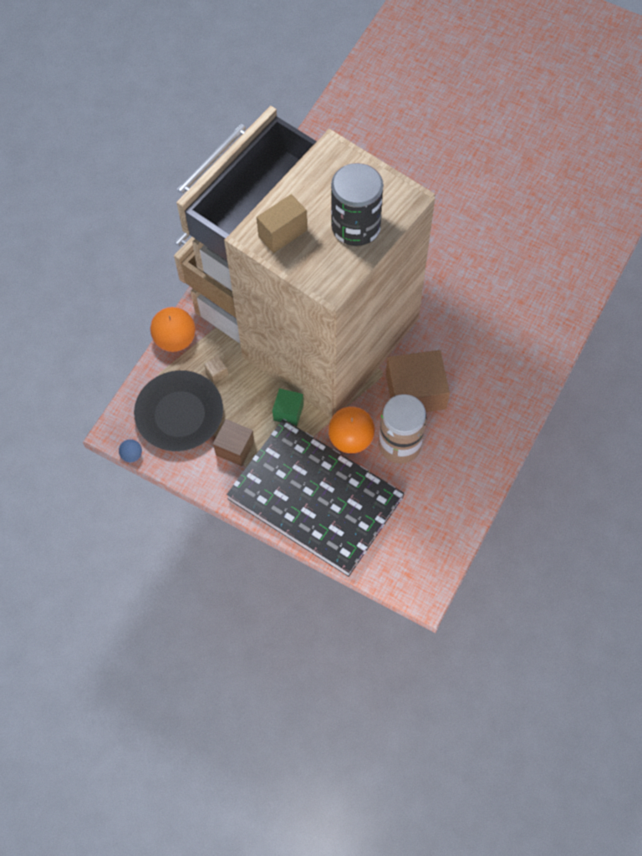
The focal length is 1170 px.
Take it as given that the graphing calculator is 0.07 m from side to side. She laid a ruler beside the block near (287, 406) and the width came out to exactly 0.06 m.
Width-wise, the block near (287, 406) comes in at 0.06 m.
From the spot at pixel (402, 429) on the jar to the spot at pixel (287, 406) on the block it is 0.28 m.
